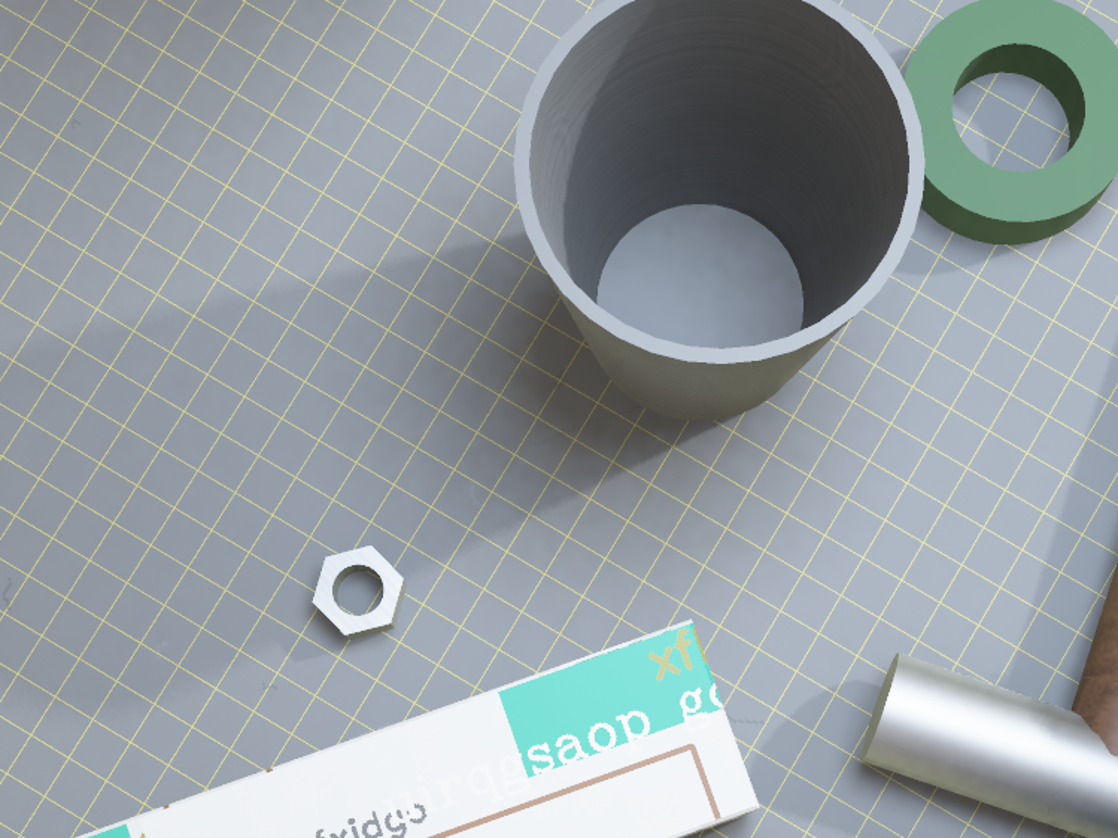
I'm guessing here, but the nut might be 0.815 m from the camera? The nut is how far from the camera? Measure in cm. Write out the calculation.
True size ≈ 2.3 cm
Edge pixels: (326, 558), (394, 626)
Apparent size = √((394 - 326)² + (626 - 558)²) = 96 px
Focal length ≈ 2200 px
Distance = focal length × true size / apparent size = 2200 × 2.3 / 96 = 52.7 cm
